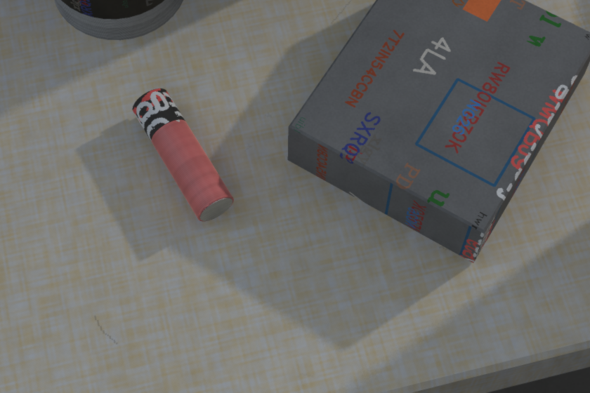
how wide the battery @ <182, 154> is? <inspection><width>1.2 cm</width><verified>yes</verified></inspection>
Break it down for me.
Actual size ~ 1.2 cm (from the question)
So the width is 1.2 cm.
